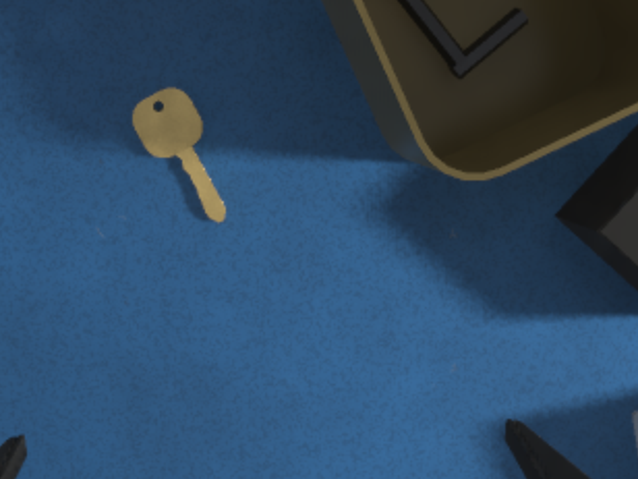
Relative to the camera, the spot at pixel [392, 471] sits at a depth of 28.7 cm.
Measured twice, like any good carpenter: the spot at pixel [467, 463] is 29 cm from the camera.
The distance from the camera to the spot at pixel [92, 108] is 24.7 cm.
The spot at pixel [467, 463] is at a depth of 29 cm.
